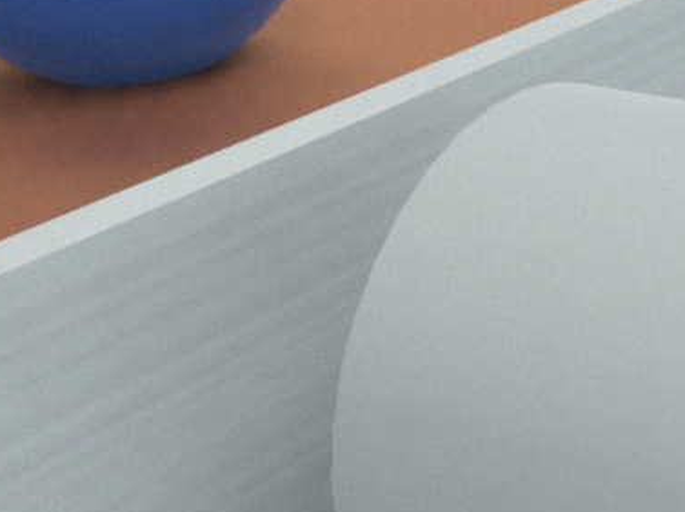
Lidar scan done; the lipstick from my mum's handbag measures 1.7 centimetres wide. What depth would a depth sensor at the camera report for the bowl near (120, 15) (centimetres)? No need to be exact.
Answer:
47 centimetres
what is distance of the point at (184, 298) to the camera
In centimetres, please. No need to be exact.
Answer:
20 centimetres
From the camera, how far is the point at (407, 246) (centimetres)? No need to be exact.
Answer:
17 centimetres
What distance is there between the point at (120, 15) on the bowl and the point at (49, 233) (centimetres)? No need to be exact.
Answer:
29 centimetres
